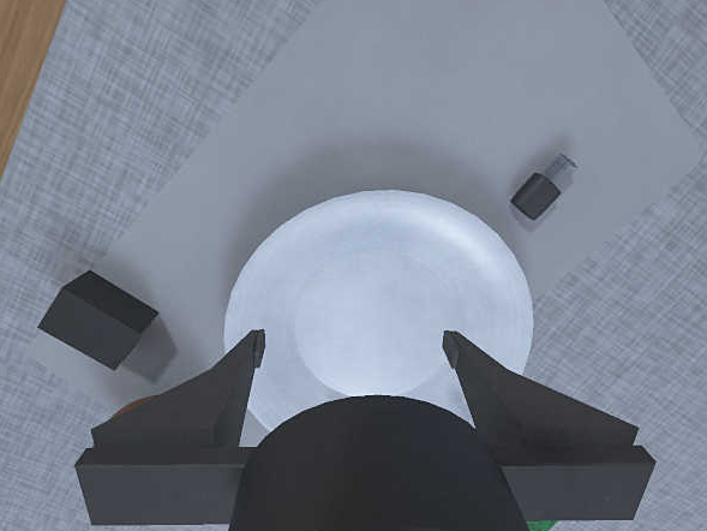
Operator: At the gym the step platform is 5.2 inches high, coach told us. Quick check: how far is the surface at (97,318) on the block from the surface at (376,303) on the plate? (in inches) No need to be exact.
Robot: 6 inches.
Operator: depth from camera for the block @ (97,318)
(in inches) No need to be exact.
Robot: 9 inches.
